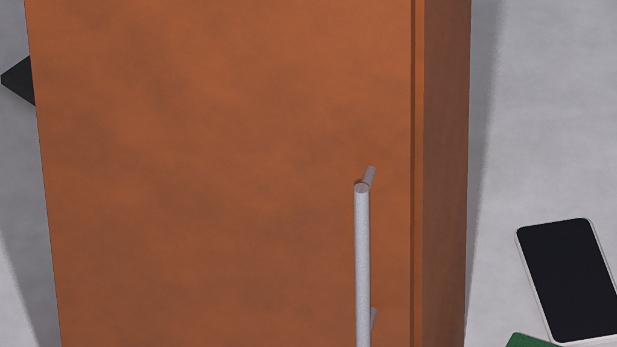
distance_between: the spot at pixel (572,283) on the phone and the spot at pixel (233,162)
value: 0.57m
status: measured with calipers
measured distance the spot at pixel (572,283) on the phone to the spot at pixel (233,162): 0.57m
